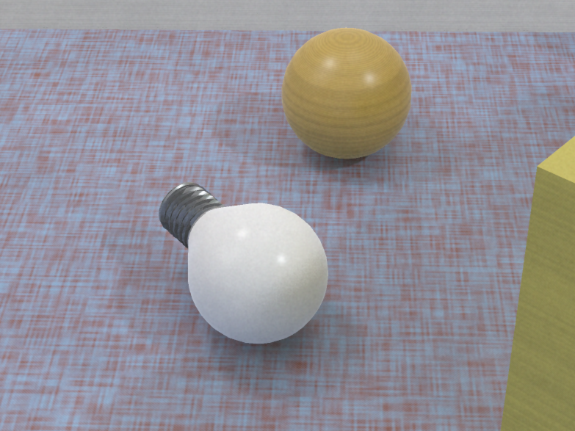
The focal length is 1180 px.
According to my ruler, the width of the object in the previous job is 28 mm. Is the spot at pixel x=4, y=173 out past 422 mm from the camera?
Yes
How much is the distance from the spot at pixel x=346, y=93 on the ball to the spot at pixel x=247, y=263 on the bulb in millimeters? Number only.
135
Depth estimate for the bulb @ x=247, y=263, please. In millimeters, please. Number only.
472
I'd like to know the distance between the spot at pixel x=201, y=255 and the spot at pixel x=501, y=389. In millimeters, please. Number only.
135
